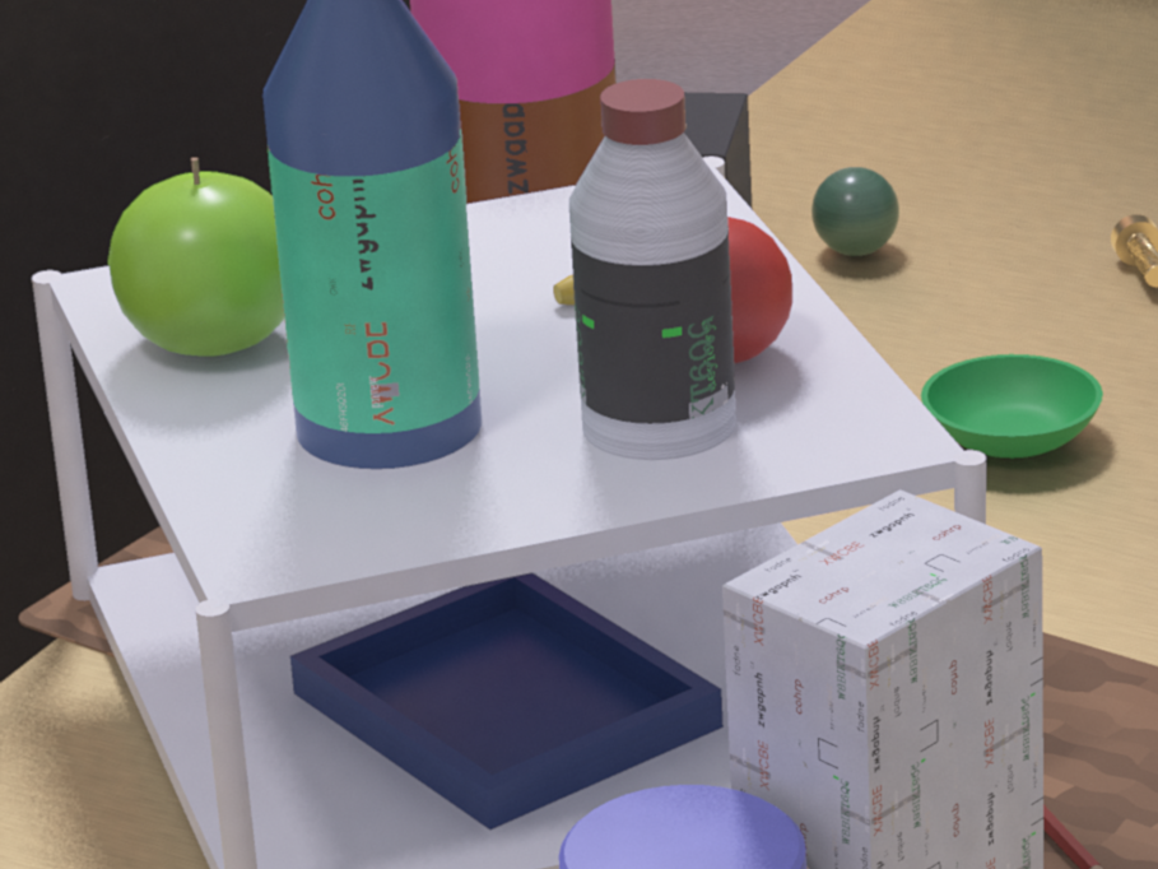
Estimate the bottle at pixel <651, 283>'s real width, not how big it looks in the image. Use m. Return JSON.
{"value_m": 0.06}
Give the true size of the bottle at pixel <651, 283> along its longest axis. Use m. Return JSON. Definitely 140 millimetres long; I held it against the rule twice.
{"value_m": 0.14}
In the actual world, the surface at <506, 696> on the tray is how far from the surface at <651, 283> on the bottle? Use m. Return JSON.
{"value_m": 0.22}
